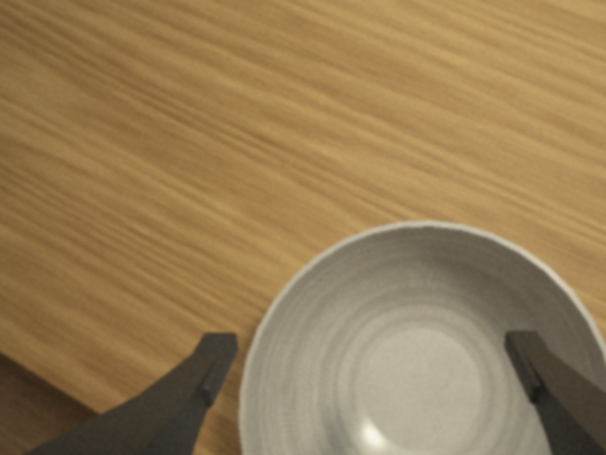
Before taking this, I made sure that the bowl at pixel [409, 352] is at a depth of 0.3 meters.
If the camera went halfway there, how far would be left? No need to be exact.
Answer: 0.15 meters
